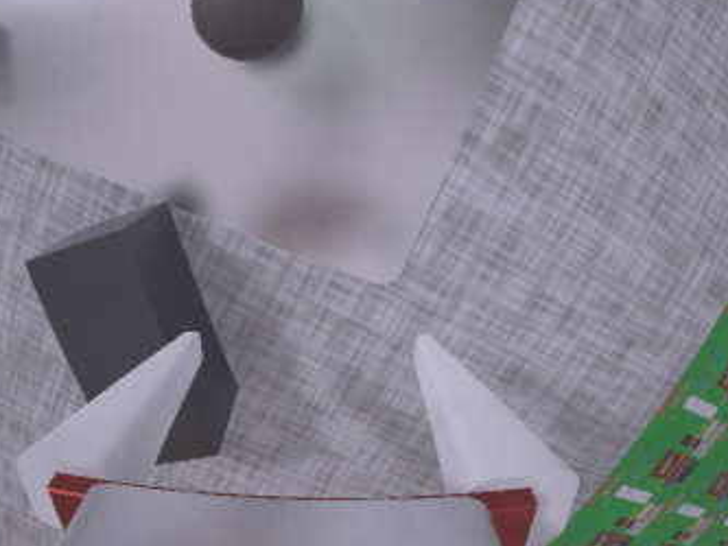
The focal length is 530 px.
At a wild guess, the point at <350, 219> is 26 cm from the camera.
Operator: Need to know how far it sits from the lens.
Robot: Approximately 20.9 cm
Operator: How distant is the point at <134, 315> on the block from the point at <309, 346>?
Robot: Approximately 8.3 cm
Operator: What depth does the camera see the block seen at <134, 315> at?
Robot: Approximately 16.4 cm
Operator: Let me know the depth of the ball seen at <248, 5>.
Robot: Approximately 14.5 cm
